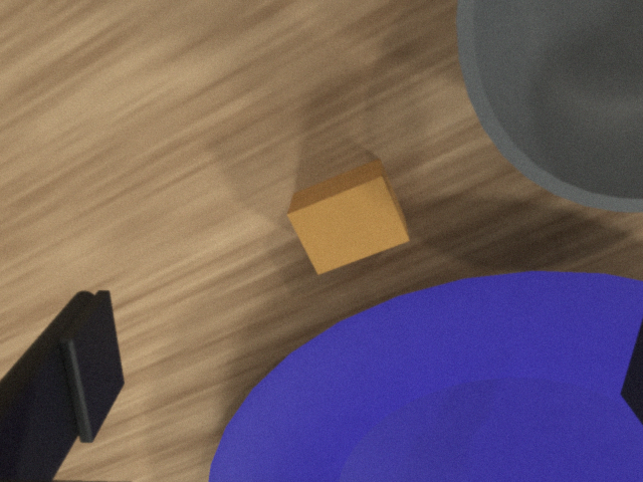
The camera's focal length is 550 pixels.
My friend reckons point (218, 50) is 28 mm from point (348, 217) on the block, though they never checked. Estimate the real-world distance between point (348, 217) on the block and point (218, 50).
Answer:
Approximately 49 mm.
